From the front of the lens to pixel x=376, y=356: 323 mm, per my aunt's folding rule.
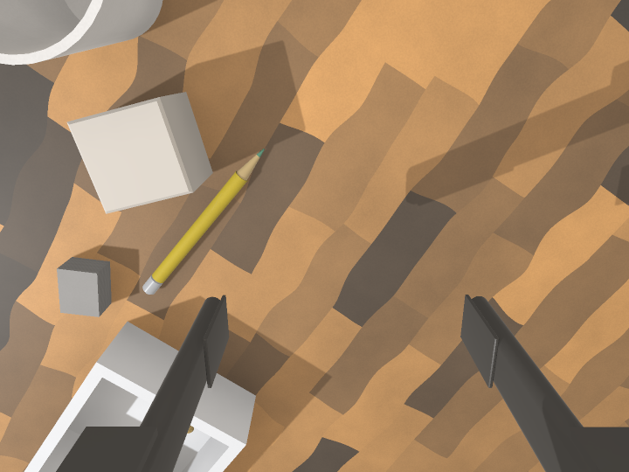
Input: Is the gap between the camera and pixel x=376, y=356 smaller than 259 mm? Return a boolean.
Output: false
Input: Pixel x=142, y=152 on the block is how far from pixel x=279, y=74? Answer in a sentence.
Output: Pixel x=142, y=152 on the block and pixel x=279, y=74 are 88 mm apart.
